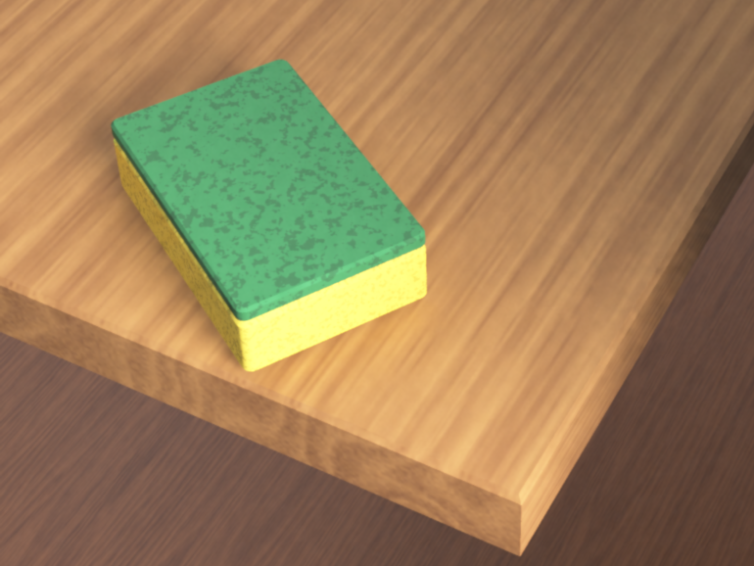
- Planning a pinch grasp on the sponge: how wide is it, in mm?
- 70 mm
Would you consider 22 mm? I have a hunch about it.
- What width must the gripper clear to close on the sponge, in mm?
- 70 mm
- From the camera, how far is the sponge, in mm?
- 574 mm
